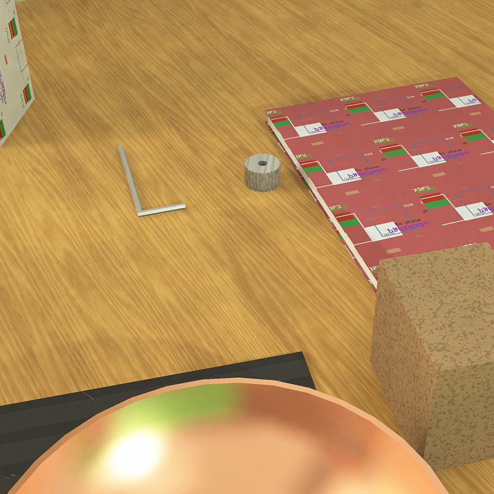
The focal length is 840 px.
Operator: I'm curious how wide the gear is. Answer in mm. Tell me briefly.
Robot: Probably around 24 mm.
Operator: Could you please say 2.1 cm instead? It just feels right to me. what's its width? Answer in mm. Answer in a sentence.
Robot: It measures about 24 mm.
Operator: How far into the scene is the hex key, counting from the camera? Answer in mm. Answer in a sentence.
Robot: It's 559 mm away.
